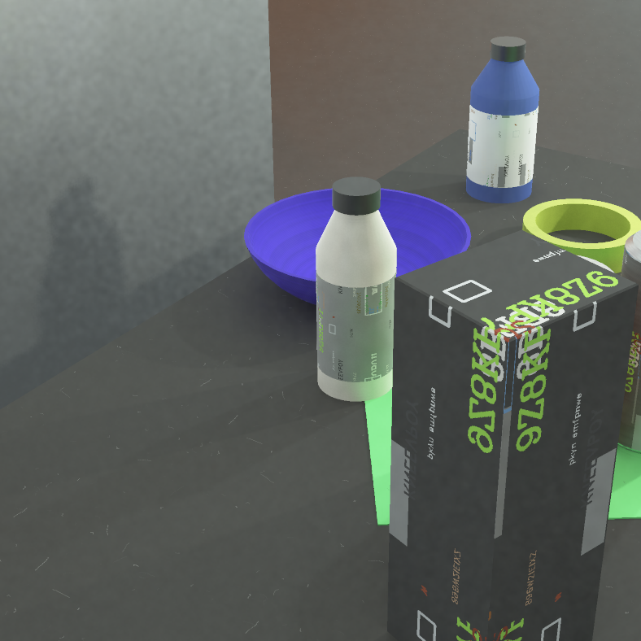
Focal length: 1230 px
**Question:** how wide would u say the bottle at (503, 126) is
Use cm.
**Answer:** It measures about 5.7 centimetres.

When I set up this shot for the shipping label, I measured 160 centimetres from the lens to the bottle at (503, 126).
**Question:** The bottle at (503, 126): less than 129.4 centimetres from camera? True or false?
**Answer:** false

